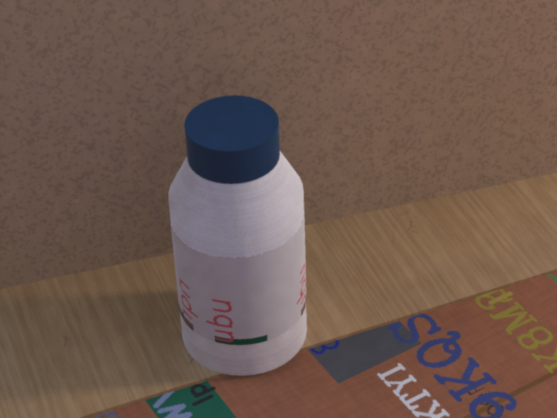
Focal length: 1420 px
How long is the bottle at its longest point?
around 99 millimeters
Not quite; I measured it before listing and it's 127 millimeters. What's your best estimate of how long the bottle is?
No need to estimate: it's 127 millimeters.
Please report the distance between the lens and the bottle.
It's 581 millimeters away.
